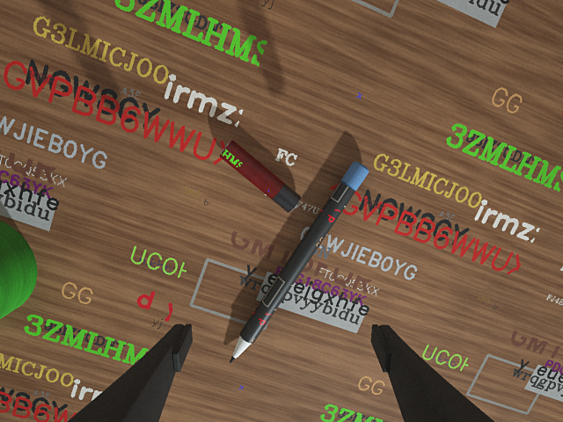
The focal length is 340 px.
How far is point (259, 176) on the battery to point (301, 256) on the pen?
~46 millimeters

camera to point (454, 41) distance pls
165 millimeters from the camera.

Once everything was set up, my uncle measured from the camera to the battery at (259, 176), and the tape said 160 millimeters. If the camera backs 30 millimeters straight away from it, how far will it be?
It works out to 190 millimeters.

